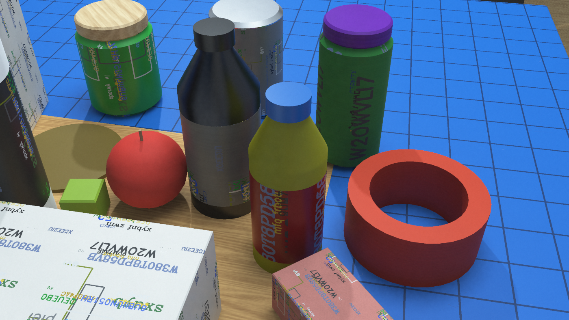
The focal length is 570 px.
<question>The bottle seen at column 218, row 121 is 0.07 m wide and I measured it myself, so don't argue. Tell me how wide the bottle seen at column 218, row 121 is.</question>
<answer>0.07 m.</answer>
